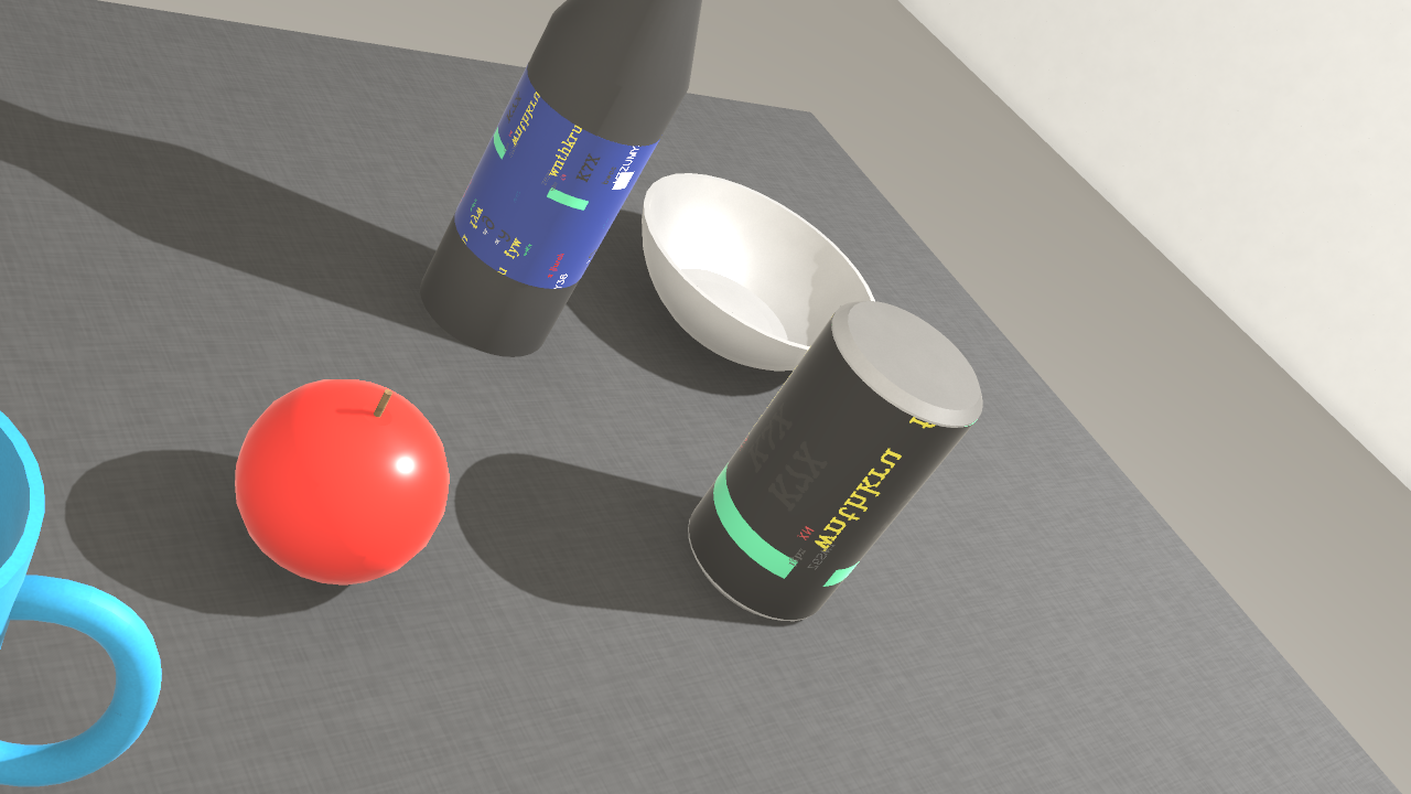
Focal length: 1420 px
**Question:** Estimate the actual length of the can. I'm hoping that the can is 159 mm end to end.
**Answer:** 132 mm

